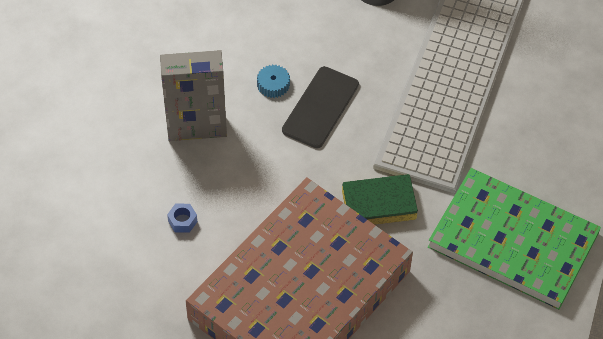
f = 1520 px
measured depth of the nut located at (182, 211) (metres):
2.28
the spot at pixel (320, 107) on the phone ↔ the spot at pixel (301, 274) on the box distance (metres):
0.33
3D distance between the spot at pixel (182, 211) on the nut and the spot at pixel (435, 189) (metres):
0.39
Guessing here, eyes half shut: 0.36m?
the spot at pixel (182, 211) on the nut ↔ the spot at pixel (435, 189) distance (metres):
0.39
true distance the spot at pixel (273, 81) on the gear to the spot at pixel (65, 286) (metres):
0.47
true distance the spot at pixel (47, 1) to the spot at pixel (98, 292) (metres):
0.55
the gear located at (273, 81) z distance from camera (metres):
2.4
